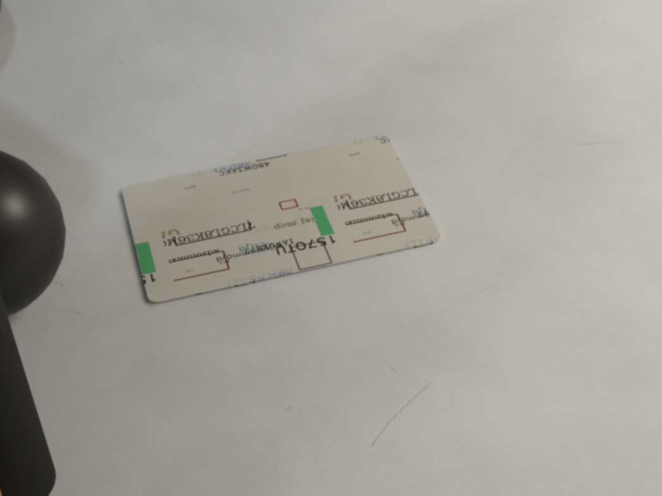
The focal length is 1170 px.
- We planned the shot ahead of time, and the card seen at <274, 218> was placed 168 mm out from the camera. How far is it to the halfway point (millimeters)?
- 84 mm.
